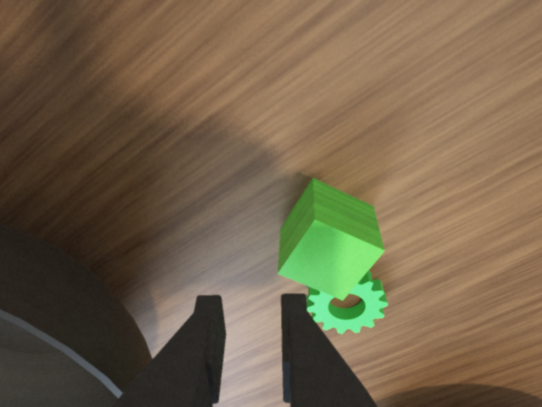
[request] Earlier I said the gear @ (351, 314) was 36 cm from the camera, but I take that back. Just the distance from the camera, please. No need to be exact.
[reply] 20 cm
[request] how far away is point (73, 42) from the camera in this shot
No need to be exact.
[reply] 14 cm
